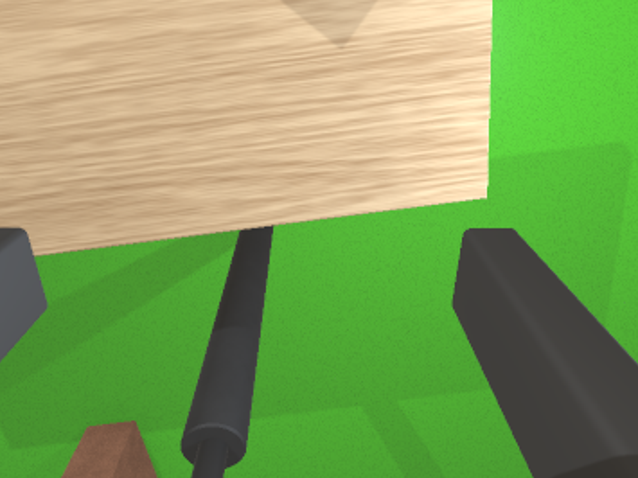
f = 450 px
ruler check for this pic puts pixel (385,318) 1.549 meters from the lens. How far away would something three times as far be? 4.647 meters
